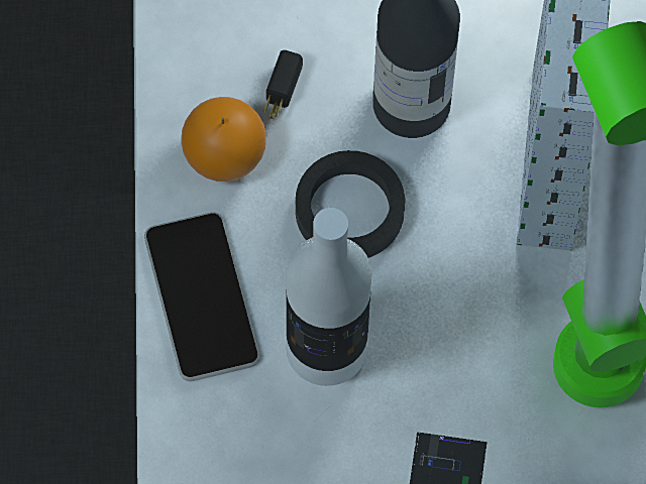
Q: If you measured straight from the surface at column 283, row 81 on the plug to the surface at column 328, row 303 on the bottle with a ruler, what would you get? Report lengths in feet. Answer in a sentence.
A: My estimate is 1.1 ft.
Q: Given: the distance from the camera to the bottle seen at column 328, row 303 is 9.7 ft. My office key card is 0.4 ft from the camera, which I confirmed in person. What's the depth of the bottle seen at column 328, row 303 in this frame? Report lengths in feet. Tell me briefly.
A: 9.7 ft, going by the figure you gave.
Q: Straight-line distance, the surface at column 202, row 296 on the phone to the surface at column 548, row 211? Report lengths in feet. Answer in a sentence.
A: It comes to 1.1 ft.
